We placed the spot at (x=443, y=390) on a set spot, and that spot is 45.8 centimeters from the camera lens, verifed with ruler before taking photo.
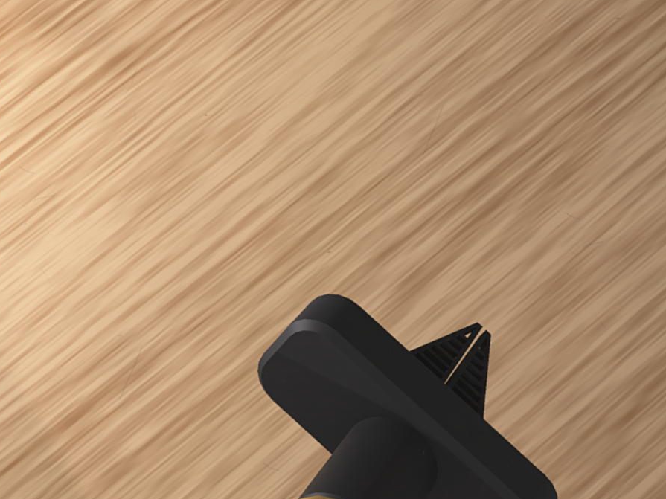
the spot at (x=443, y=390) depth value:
45.8 centimeters.
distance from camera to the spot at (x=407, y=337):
65.9 centimeters.
